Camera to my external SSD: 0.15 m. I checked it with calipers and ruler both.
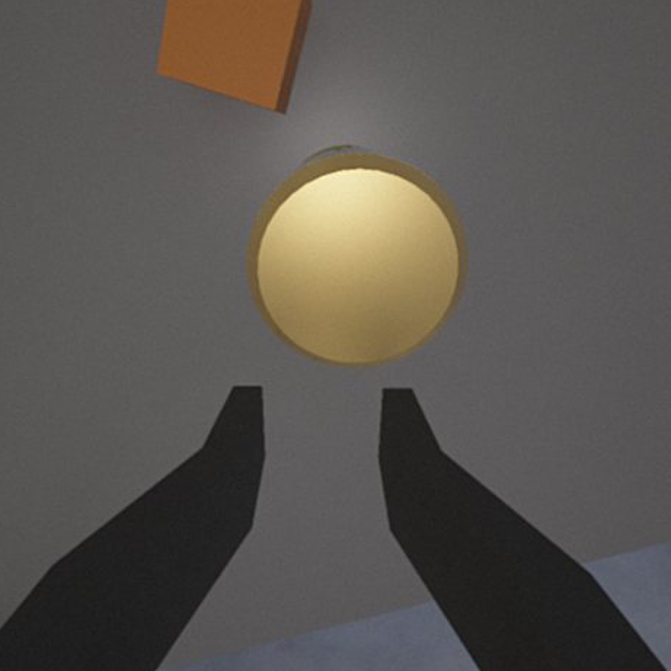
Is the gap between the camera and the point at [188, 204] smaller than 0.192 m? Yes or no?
No.
